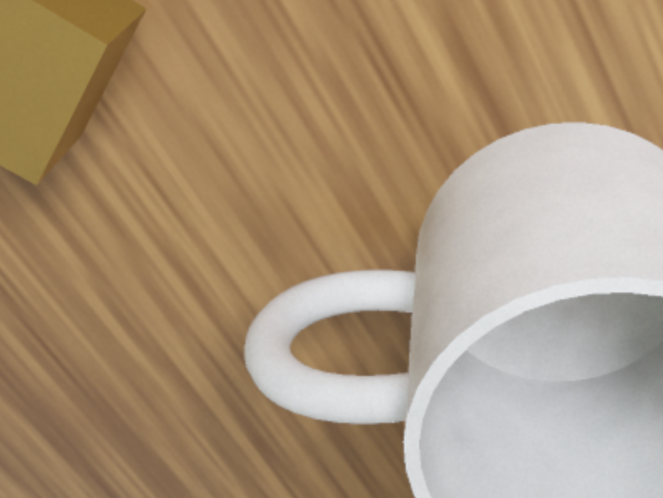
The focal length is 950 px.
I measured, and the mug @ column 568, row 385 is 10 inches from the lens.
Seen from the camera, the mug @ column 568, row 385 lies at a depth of 10 inches.
